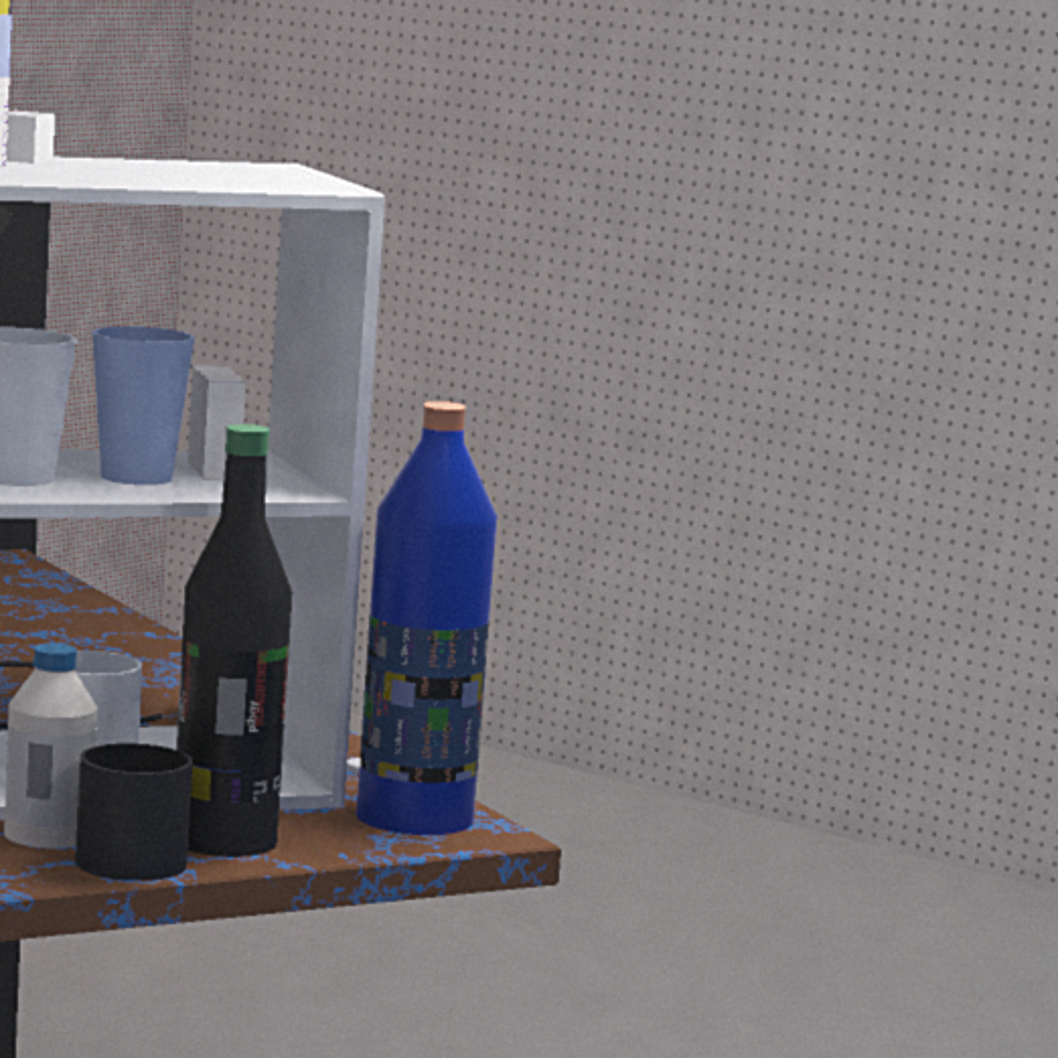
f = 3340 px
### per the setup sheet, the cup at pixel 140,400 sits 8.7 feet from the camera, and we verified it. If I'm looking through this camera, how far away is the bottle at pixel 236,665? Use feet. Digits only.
8.3

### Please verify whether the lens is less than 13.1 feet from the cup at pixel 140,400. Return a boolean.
True

